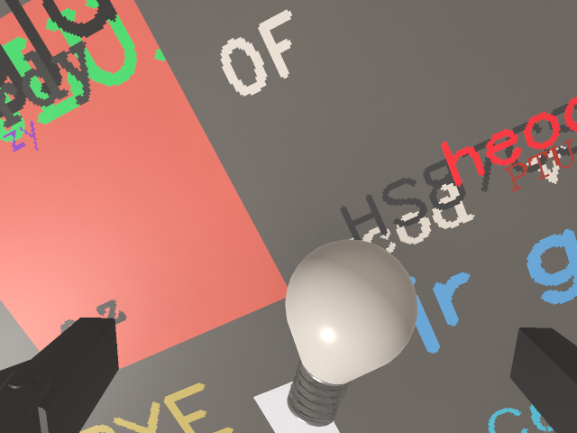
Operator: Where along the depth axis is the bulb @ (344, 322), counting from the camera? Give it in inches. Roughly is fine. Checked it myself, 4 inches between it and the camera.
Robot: 4 inches
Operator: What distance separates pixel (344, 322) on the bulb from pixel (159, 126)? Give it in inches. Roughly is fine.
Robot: ~3 inches
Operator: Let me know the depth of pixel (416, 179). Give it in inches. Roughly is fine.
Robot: ~5 inches
